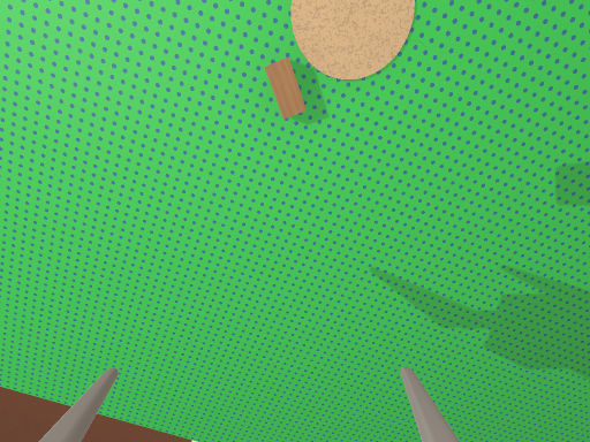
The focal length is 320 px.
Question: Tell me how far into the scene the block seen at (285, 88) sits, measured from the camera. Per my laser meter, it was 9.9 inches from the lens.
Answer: 9.9 inches.

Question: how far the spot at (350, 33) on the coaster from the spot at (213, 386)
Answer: 16.9 inches.

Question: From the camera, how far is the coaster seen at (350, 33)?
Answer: 10.1 inches.

